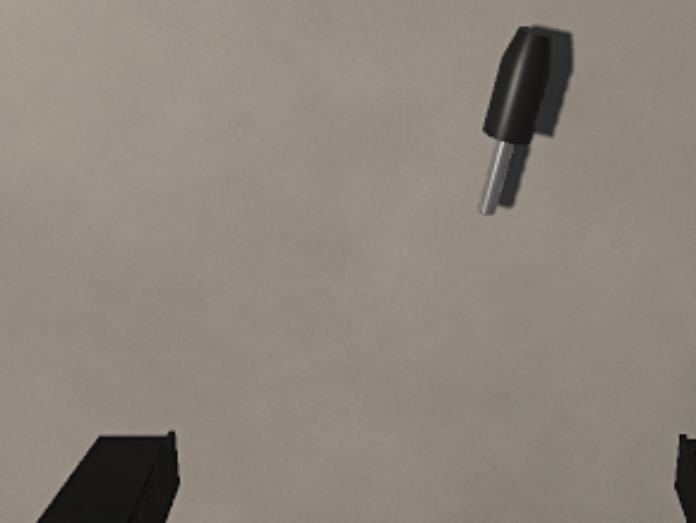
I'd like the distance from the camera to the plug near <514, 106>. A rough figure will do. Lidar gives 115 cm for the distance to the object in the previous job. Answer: 20 cm.
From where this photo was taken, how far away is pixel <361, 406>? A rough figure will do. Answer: 25 cm.
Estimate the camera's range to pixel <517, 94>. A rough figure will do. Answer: 20 cm.
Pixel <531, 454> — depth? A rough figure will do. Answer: 25 cm.
